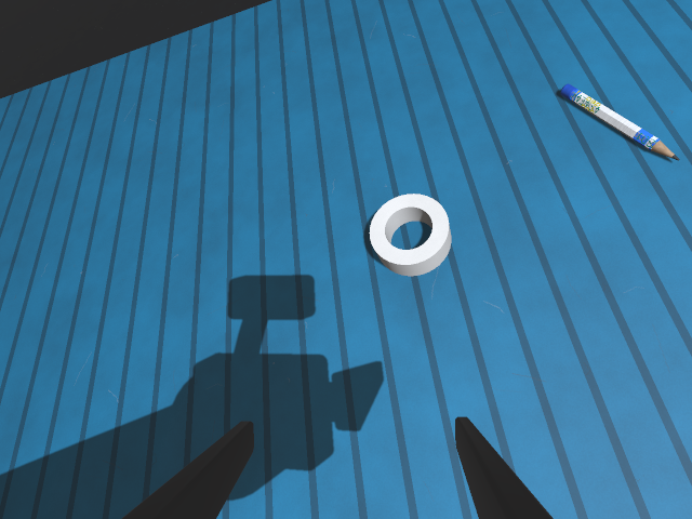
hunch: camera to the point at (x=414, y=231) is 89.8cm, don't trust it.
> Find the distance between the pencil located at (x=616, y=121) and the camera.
About 24.7cm
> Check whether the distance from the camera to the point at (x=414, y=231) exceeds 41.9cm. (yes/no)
No
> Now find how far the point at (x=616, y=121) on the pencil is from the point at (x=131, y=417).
About 39cm
